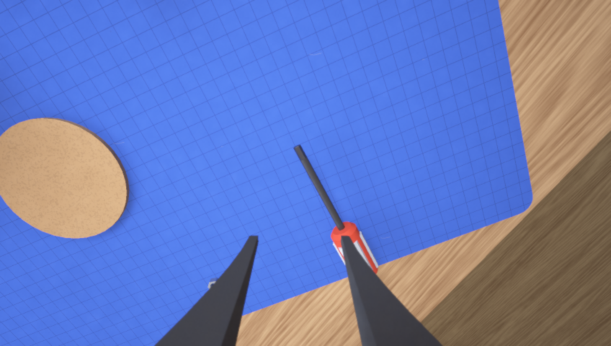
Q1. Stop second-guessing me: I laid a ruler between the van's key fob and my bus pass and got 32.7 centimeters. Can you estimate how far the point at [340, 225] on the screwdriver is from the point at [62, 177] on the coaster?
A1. about 20.8 centimeters

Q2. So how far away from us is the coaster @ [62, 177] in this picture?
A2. about 21.5 centimeters

